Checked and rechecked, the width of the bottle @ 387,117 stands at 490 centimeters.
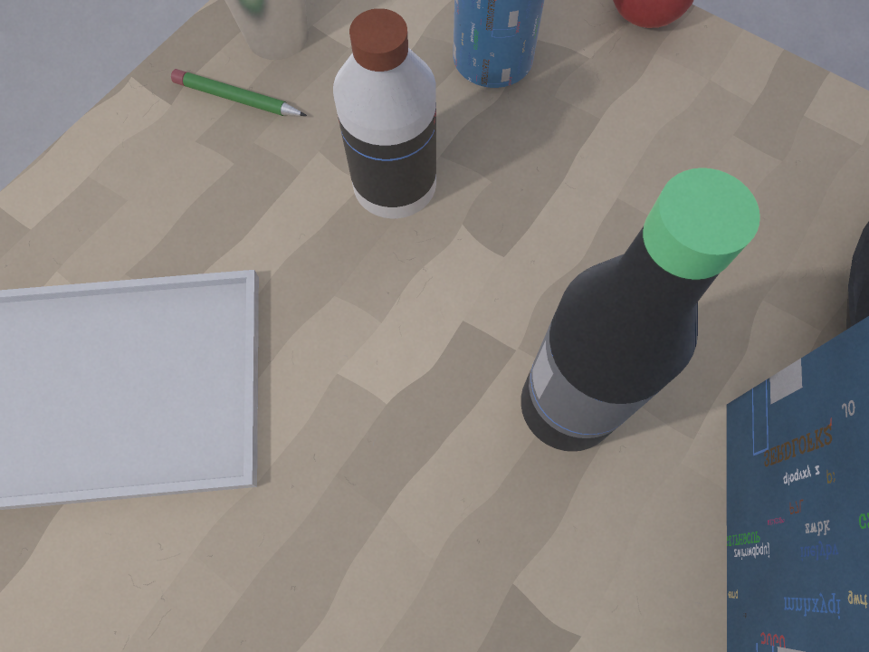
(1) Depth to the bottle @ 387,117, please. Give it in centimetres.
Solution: 37 centimeters
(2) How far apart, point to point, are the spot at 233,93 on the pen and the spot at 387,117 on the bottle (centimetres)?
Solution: 18.1 centimeters
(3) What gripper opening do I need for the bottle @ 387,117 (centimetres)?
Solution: About 5.6 centimeters, going by the photo. Is 490 centimeters a typo?
